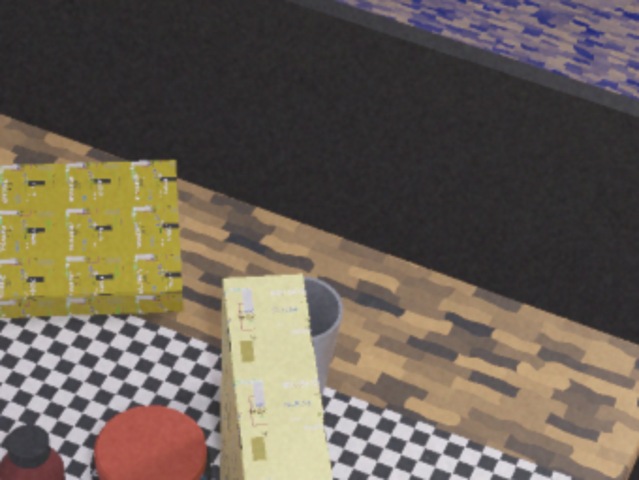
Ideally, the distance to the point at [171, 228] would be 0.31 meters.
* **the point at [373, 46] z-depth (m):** 1.69
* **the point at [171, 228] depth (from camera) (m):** 1.64
